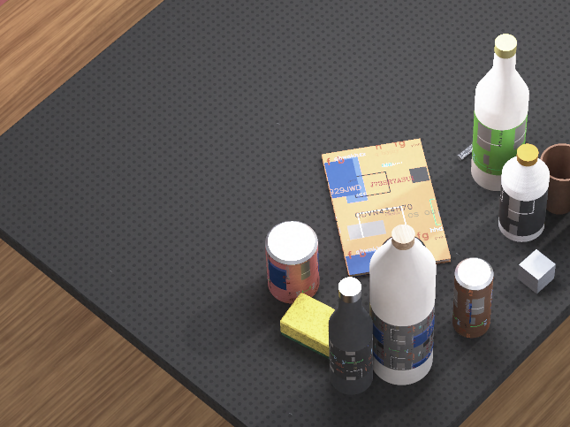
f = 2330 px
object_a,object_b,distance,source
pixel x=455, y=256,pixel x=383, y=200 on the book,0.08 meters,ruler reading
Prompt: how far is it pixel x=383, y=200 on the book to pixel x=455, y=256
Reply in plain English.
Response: Between pixel x=383, y=200 on the book and pixel x=455, y=256, the distance is 0.08 meters.

